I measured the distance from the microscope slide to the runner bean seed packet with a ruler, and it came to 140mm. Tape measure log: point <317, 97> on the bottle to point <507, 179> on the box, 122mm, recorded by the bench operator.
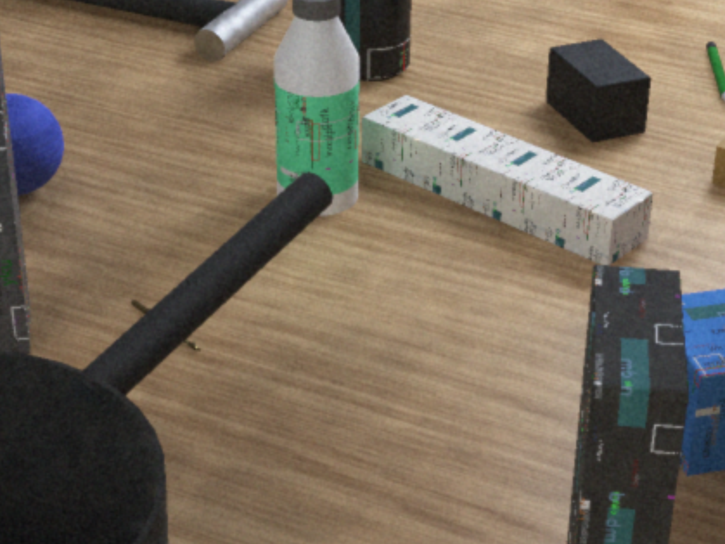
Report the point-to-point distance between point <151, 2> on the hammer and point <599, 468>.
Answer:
722mm
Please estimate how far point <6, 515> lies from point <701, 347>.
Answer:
327mm
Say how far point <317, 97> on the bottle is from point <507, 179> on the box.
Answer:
122mm
